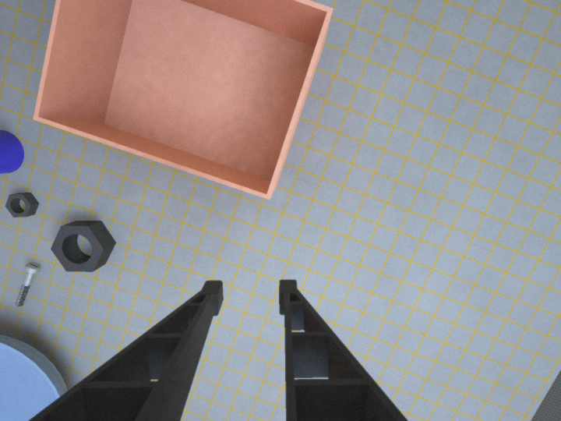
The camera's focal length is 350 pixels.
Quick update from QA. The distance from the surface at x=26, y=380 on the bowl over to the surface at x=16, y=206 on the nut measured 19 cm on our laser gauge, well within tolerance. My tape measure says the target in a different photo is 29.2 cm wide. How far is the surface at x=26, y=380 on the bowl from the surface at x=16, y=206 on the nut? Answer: 19 cm.
